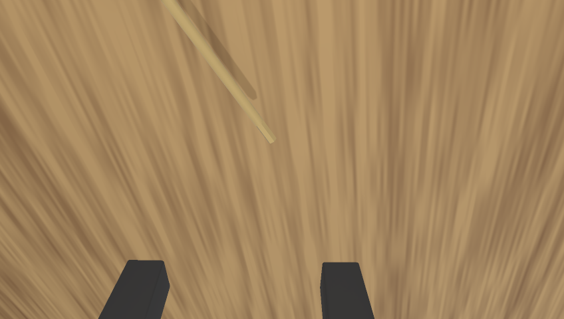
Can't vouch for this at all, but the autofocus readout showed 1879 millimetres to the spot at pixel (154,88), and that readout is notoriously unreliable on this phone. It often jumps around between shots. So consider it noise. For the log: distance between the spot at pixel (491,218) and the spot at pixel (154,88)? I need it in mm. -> Approximately 176 millimetres.
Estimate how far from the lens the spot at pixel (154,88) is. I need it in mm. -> Approximately 159 millimetres.
